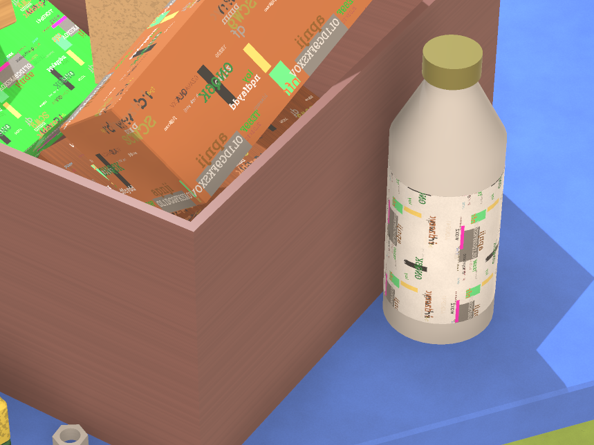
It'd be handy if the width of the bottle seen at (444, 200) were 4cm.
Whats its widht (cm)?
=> Approximately 5.9cm.
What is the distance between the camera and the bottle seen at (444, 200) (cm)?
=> Approximately 118.1cm.
